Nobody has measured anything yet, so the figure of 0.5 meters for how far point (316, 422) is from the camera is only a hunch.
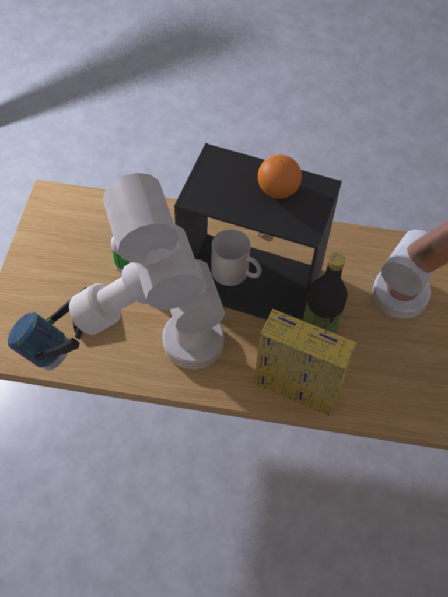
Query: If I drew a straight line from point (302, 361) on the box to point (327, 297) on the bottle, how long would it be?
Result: ~0.14 meters
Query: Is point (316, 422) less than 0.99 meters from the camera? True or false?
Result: false
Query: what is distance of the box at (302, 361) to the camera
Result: ~1.46 meters
